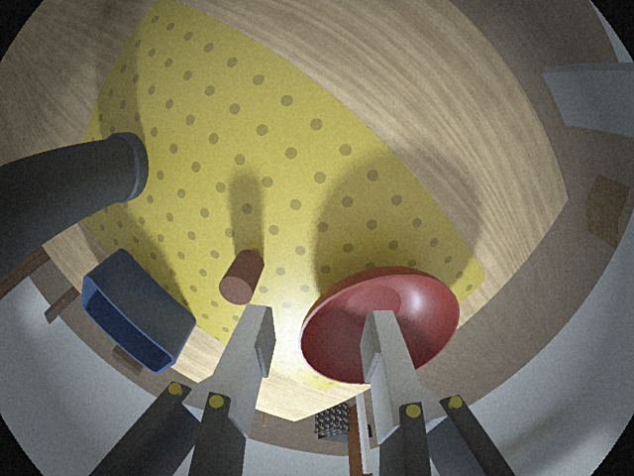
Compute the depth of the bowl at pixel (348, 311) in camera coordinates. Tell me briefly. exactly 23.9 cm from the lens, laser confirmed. 23.9 cm, going by the figure you gave.
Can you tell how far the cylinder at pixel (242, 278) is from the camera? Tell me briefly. 17.1 cm.
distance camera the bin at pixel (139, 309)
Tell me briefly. Depth: 19 cm.
